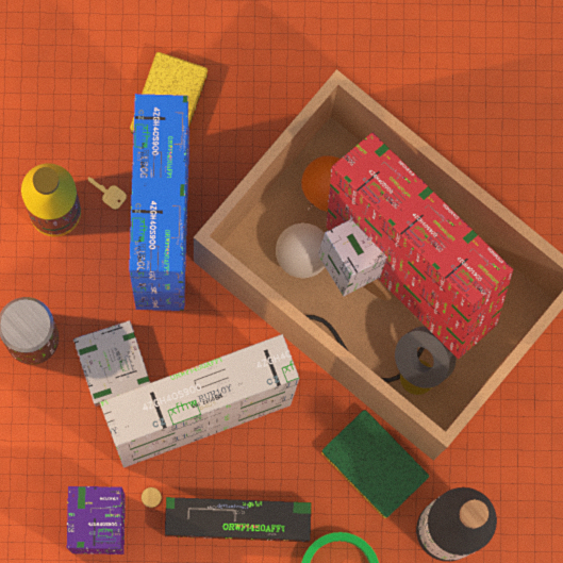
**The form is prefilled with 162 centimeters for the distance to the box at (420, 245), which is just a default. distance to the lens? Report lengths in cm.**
276

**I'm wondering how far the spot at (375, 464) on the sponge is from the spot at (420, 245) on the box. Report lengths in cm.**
34

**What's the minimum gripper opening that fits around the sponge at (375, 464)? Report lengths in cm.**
7

